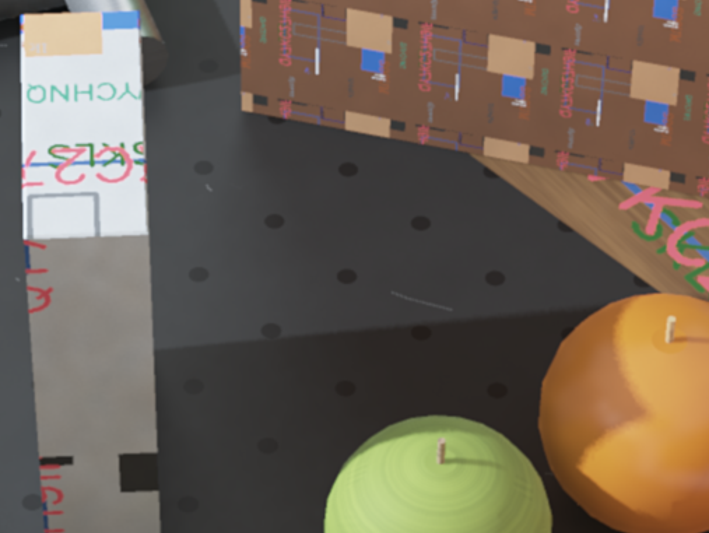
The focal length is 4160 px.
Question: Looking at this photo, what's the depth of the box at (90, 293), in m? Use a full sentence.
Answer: The distance between the lens and the box at (90, 293) is 1.26 metres.

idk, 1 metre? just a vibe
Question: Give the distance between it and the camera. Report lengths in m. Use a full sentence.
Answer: The camera is separated from the box at (90, 293) by 1.26 metres.

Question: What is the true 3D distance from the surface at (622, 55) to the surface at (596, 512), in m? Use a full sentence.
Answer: The surface at (622, 55) and the surface at (596, 512) are 0.18 metres apart.

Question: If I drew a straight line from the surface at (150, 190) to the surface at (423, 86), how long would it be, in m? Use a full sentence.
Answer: In the real scene, the surface at (150, 190) and the surface at (423, 86) are separated by 0.1 metres, point to point.

